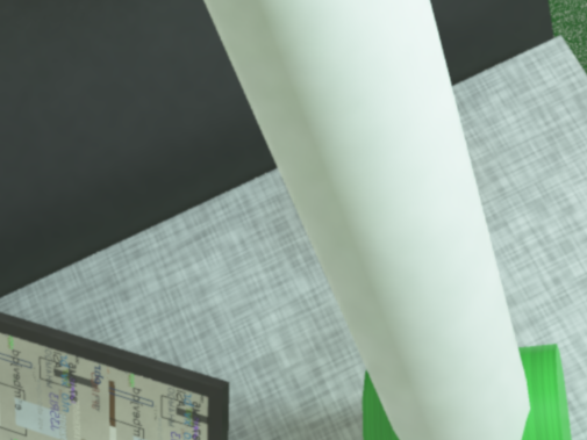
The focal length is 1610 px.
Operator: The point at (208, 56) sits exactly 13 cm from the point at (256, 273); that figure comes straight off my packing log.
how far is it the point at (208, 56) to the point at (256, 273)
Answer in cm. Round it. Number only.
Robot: 13
